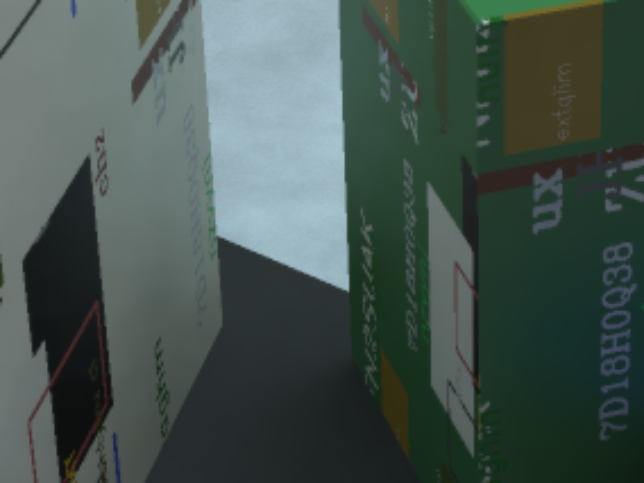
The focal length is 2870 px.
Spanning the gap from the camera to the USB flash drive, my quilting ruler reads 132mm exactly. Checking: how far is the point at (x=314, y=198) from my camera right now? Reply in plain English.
Approximately 822mm.
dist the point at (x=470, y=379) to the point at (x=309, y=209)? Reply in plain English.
Straight line: 181mm.
